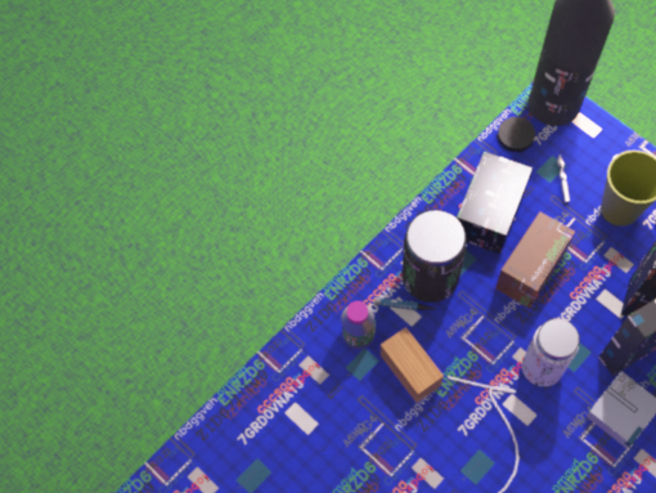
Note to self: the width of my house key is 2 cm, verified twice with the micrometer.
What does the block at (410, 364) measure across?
About 5.1 cm
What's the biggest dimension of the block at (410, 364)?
About 9.5 cm
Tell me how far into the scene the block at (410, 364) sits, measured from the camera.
About 128 cm
